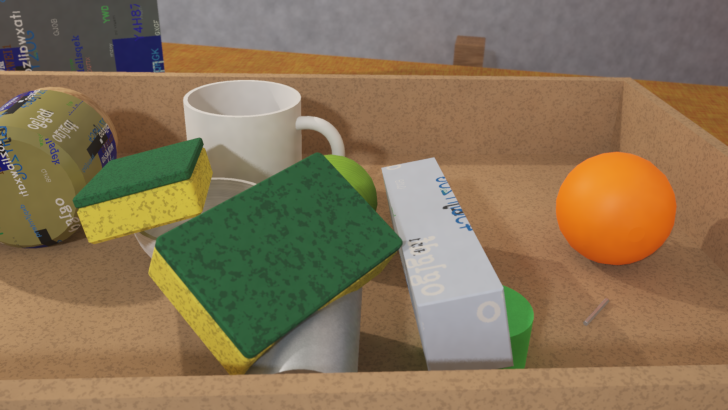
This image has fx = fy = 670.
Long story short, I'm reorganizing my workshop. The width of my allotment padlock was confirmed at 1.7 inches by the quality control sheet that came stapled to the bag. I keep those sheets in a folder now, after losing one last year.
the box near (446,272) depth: 12.1 inches
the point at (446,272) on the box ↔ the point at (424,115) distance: 12.8 inches
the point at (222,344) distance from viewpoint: 11.4 inches
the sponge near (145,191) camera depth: 14.2 inches
